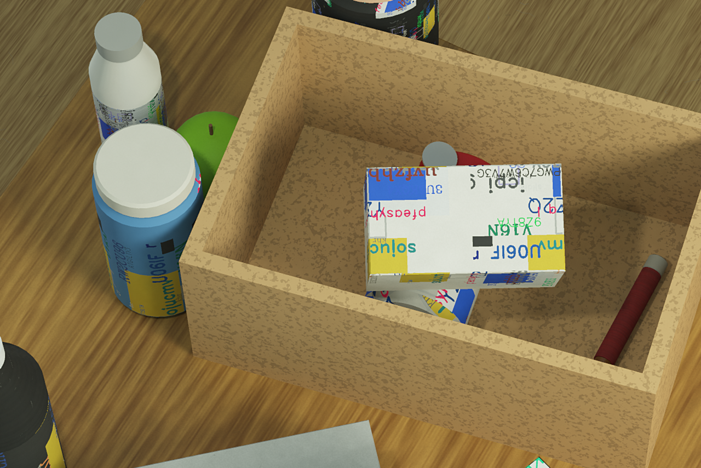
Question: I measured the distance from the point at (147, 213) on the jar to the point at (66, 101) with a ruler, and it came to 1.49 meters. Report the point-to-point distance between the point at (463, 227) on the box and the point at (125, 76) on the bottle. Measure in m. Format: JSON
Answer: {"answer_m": 0.33}

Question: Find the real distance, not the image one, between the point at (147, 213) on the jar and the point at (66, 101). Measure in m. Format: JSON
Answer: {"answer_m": 1.49}

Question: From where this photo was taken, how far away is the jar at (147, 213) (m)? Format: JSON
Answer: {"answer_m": 2.19}

